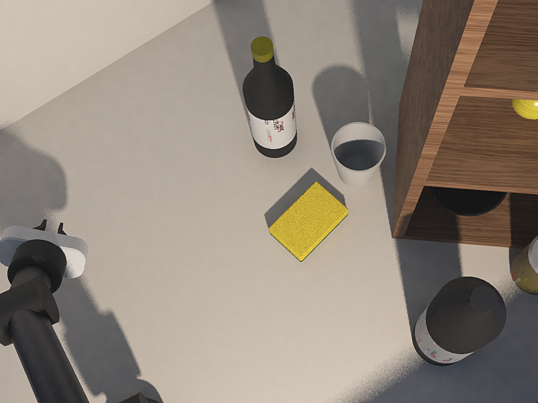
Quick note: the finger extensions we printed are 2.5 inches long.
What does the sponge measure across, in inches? 3.1 inches
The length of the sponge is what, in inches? 4.6 inches
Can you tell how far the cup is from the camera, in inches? 47.1 inches
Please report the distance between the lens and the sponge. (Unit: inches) 45.2 inches
